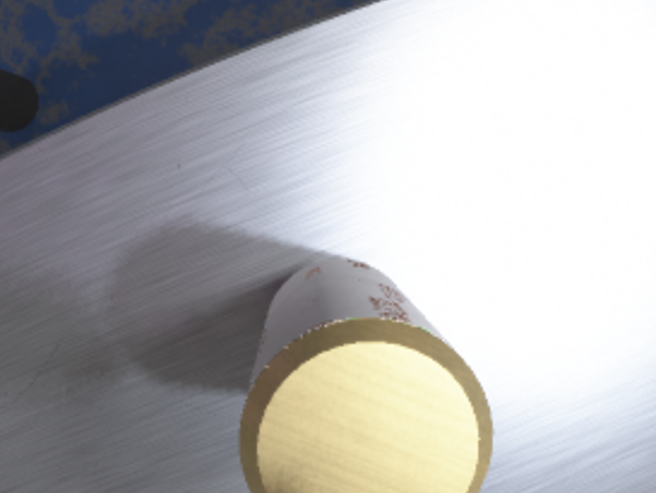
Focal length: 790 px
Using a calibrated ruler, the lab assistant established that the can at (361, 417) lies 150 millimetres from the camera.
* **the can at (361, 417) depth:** 150 millimetres
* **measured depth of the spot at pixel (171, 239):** 277 millimetres
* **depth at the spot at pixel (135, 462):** 284 millimetres
